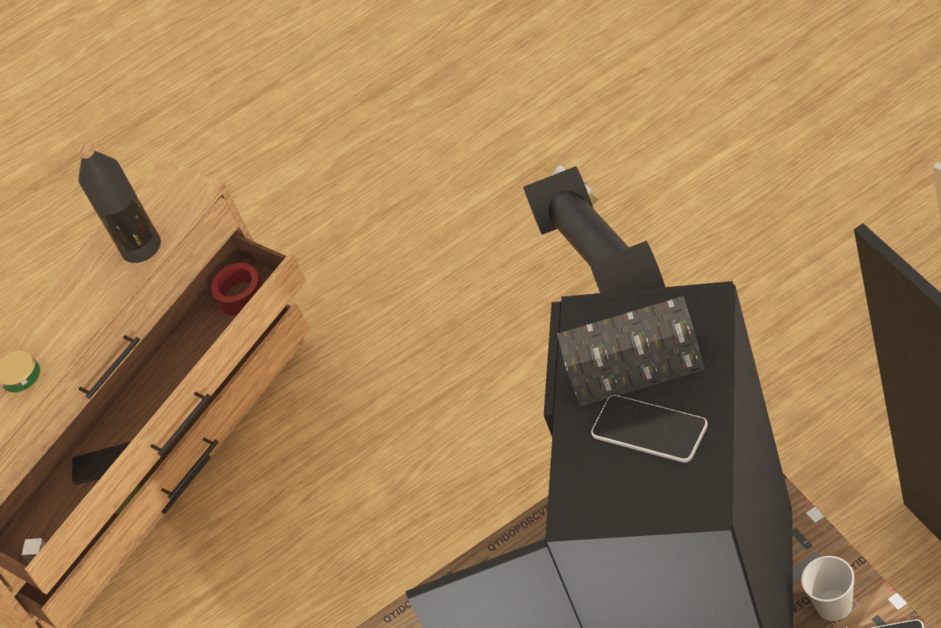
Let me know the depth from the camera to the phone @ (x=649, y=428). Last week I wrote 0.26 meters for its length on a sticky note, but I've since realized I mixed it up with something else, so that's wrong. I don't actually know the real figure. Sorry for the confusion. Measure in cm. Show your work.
Actual size ≈ 14.9 cm
Edge pixels: (599, 415), (699, 441)
Size in the image = sqrt((699 - 599)^2 + (441 - 415)^2) = 103 px
Focal length ≈ 2250 px
Distance from the camera = focal length * actual size / size in the image = 2250 * 14.9 / 103 = 325.5 cm
